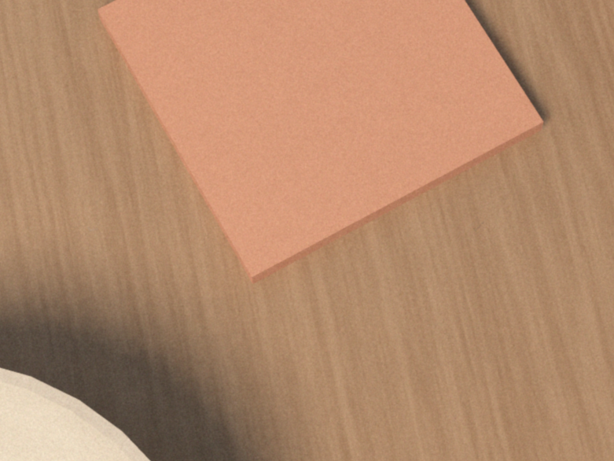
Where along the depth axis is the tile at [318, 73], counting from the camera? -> The tile at [318, 73] sits about 54.2 cm away.
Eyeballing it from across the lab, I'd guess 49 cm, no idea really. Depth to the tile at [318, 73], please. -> Depth: 54.2 cm.
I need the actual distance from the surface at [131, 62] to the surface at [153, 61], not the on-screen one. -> That's roughly 0.6 cm.
